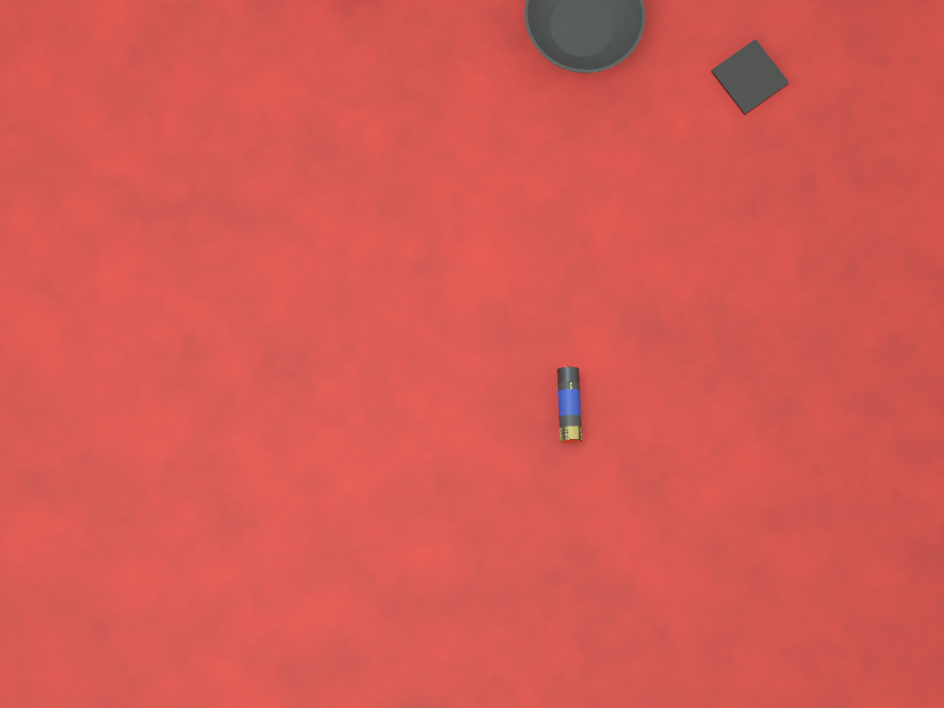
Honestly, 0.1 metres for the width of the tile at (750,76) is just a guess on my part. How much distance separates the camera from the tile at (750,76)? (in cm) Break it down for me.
Real size ≈ 5.5 cm
Opposite edges: (728, 93), (772, 60)
Size in the image = √((772 - 728)² + (93 - 60)²) = 55 px
Focal length ≈ 3380 px
Distance from the camera = focal length · real size / size in the image = 3380 · 5.5 / 55 = 338.0 cm
